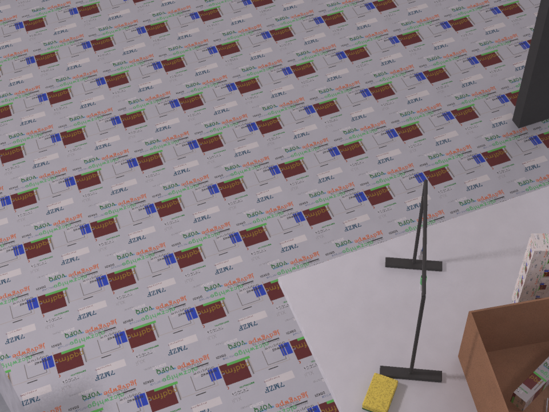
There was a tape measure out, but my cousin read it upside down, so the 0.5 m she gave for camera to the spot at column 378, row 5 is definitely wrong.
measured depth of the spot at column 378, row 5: 4.7 m
